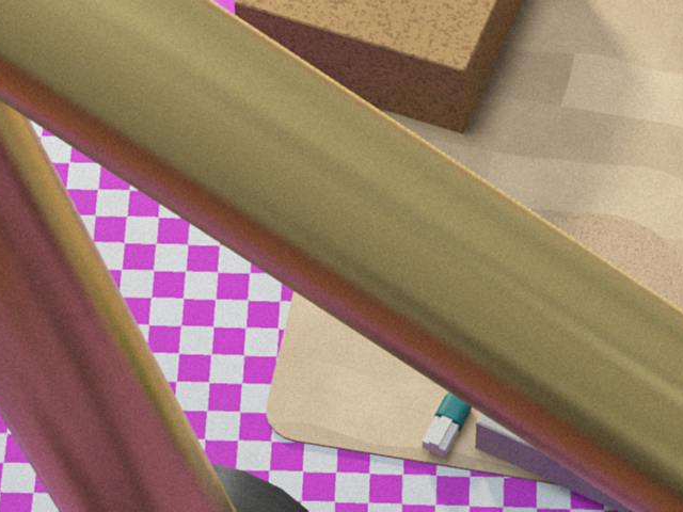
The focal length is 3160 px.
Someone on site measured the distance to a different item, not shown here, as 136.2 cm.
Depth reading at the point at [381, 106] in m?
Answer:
1.555 m
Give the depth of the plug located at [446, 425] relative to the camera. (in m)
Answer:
1.447 m
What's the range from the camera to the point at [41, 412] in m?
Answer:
1.109 m
